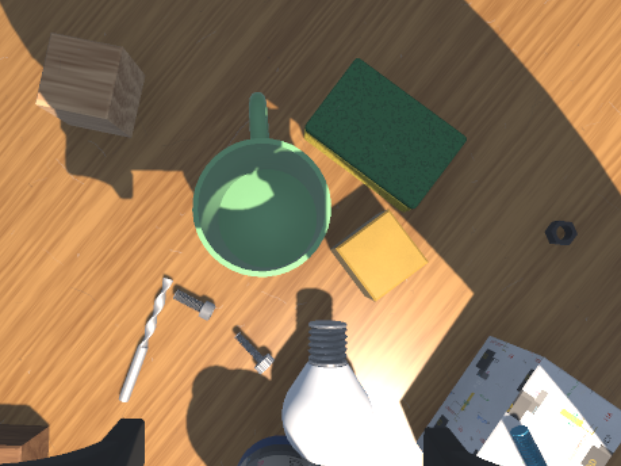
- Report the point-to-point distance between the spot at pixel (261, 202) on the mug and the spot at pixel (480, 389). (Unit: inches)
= 7.5
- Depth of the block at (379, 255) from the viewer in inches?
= 11.1
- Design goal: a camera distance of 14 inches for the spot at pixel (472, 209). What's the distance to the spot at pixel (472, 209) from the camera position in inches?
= 13
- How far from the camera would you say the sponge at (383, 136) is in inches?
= 11.9
